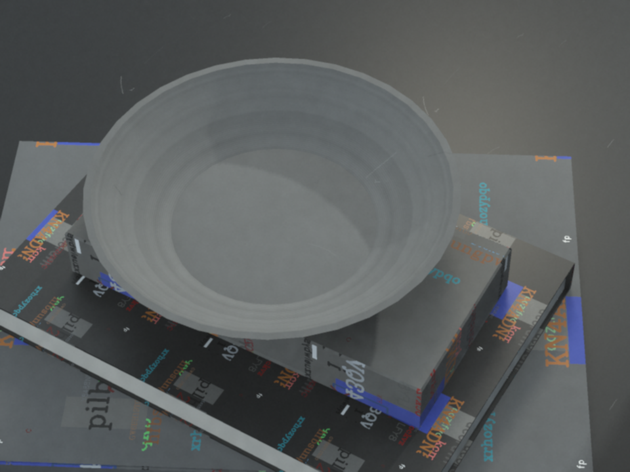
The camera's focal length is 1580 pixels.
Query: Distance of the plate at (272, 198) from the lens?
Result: 0.633 m
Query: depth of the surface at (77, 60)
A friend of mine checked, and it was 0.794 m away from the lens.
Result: 0.794 m
